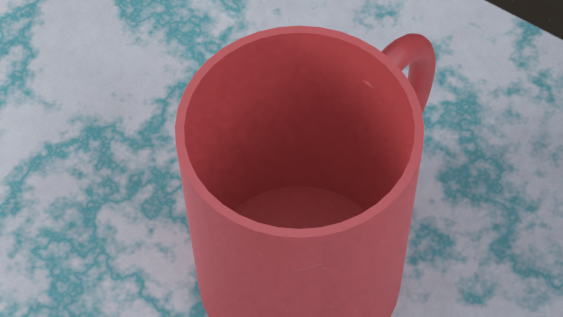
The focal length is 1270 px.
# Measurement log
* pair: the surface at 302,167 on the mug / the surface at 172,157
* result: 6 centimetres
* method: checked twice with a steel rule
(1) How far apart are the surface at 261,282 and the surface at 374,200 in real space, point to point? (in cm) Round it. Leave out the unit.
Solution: 9
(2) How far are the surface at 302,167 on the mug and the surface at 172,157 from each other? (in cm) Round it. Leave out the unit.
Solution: 6
